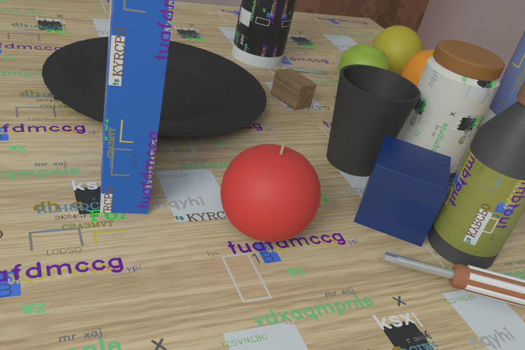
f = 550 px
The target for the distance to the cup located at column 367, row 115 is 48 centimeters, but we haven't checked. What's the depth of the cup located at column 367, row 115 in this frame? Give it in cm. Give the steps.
True size ≈ 6.6 cm
Endpoints: (332, 115), (402, 127)
Size in pixels = √((402 - 332)² + (127 - 115)²) = 71 px
Distance = focal length × true size / size in pixels = 550 × 6.6 / 71 = 51.1 cm
